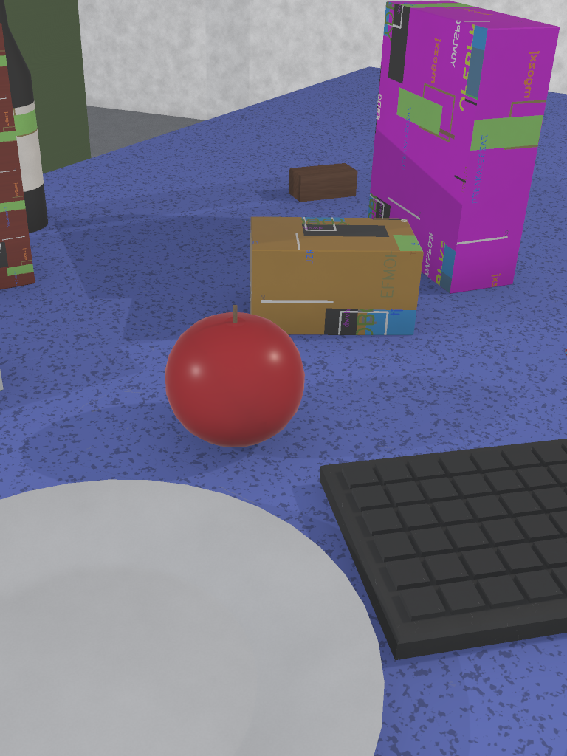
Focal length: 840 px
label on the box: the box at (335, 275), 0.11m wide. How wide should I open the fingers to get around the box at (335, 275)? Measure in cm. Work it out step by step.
Actual size = 11.0 cm (from the question)
There's nothing to calculate: the width is 11.0 cm.
